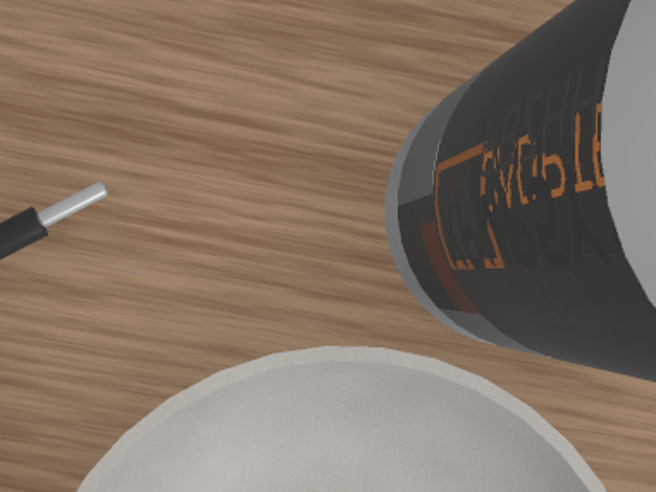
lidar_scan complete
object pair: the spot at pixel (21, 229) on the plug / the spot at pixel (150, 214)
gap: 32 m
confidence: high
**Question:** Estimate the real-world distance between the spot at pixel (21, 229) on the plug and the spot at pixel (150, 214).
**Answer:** It looks closer to 32 millimetres, so I'd double-check that 32 m.

